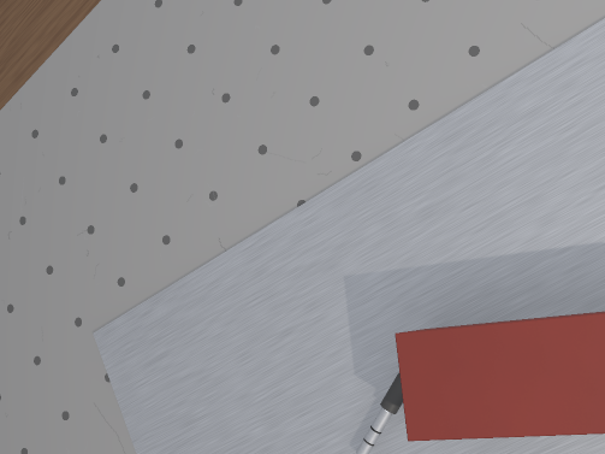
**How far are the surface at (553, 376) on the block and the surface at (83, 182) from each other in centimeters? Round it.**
33

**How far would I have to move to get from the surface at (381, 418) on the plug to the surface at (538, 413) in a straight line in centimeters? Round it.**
10

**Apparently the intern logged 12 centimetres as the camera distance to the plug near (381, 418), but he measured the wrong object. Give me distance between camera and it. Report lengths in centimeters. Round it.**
43

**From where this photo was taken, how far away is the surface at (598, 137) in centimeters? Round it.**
40

